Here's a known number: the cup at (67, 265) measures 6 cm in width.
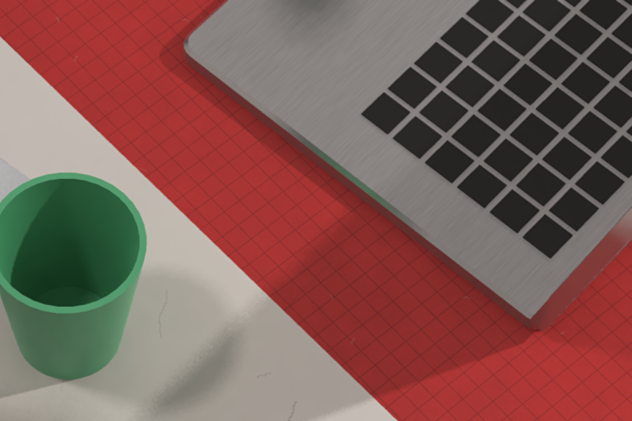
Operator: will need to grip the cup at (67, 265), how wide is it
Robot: 6 cm.
